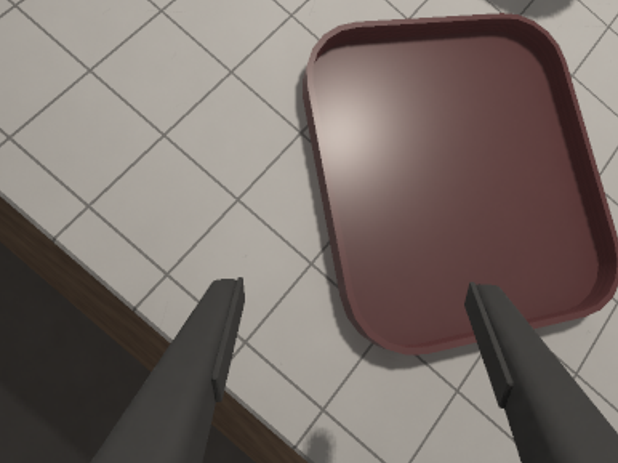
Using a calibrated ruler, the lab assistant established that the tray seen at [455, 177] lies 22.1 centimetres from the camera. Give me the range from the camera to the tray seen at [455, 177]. 22.1 centimetres.
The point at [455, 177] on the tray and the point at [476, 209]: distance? 1.9 centimetres.
